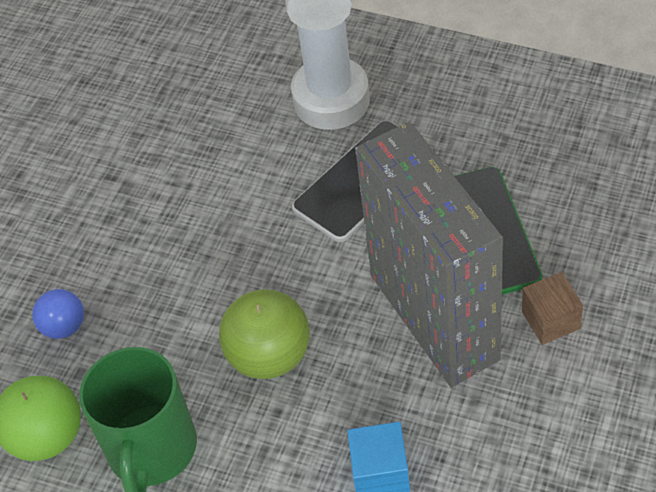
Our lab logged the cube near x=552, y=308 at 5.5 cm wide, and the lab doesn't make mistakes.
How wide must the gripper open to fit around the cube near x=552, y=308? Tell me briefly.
The cube near x=552, y=308 has a width of 5.5 cm.
